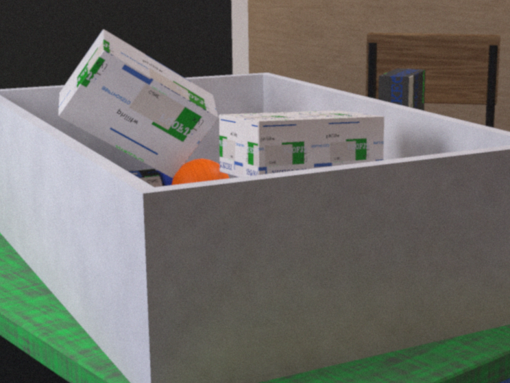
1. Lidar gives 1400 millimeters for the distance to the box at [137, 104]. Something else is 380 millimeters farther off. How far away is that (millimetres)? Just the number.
1780
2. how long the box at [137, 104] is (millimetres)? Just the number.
206
